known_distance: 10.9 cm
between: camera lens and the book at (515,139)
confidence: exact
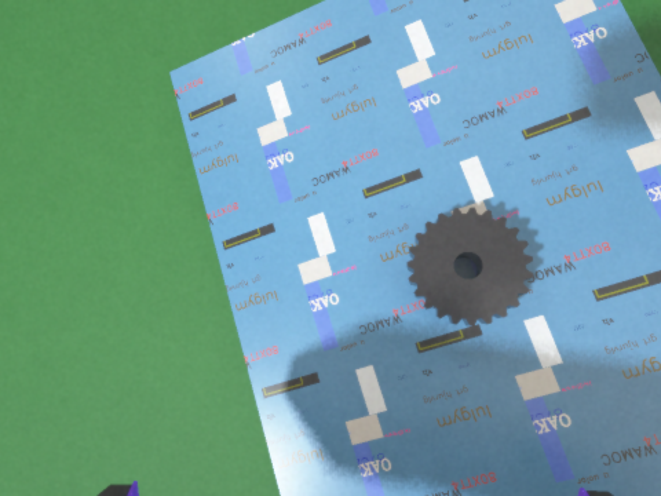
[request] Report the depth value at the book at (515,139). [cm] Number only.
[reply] 10.9
